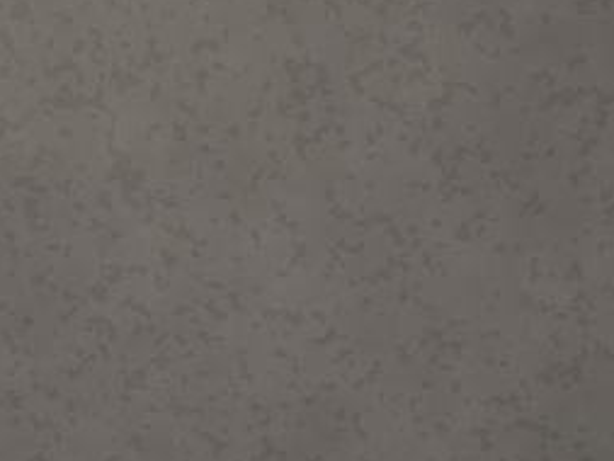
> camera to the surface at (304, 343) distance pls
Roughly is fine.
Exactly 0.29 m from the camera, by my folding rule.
0.29 m
